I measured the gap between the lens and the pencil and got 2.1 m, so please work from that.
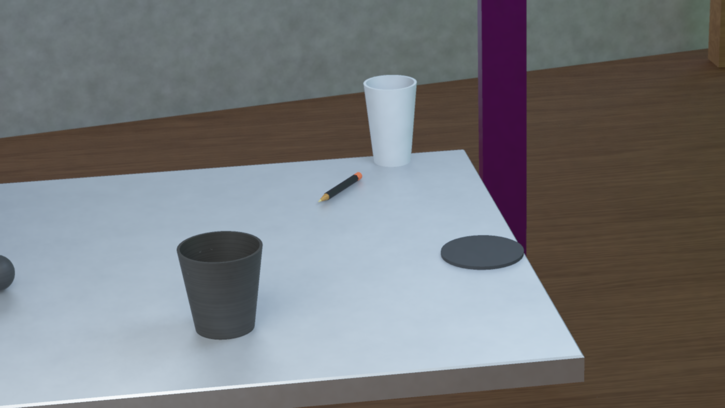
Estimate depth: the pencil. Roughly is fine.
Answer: 2.1 m
